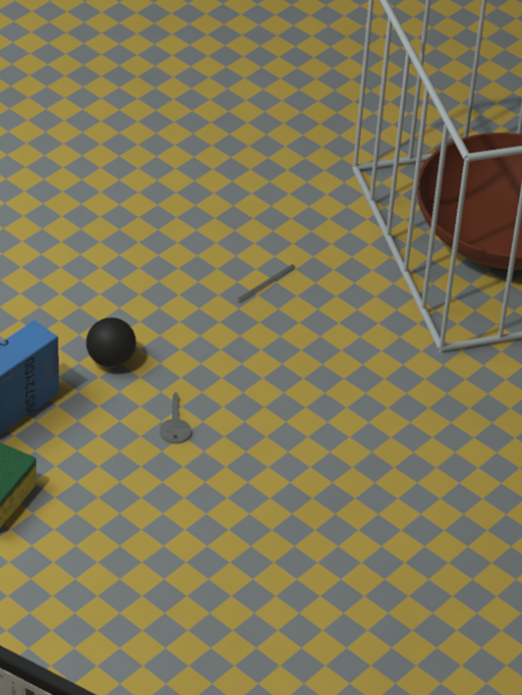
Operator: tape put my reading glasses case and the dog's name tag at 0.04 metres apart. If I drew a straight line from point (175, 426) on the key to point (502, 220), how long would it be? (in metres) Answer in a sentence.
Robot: That's roughly 0.4 metres.
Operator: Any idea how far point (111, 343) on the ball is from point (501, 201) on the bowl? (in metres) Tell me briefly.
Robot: 0.42 metres or so.
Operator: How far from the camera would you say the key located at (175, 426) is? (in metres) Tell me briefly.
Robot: 2.08 metres, roughly.
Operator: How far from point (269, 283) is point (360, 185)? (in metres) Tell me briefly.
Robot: Close to 0.16 metres.
